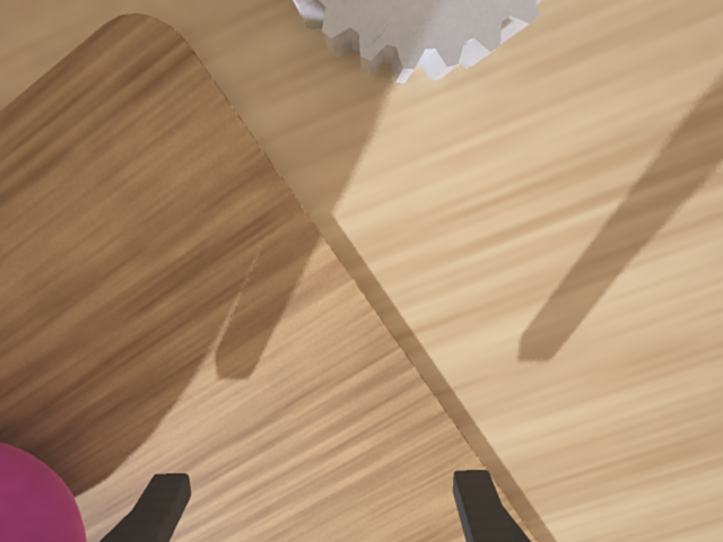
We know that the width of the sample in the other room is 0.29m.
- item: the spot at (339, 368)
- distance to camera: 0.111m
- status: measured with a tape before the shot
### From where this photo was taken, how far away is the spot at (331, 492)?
~0.122m.

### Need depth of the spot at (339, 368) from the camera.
0.111m.

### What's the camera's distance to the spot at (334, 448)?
~0.118m.

